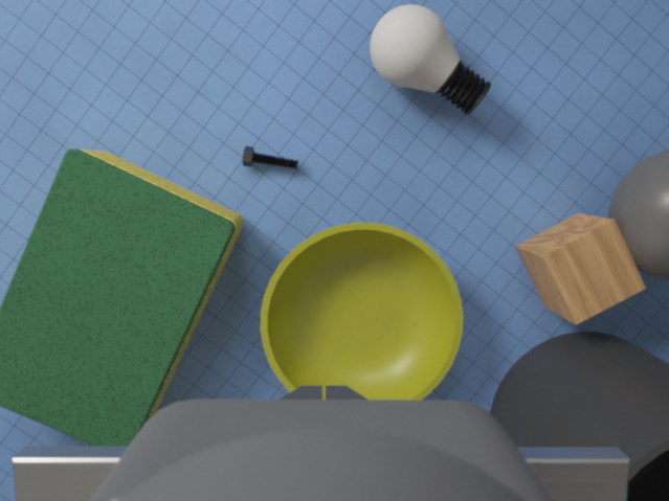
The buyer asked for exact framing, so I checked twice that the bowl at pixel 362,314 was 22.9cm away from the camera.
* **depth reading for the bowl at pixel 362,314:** 22.9cm
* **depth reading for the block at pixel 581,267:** 20.5cm
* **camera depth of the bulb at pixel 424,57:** 19.4cm
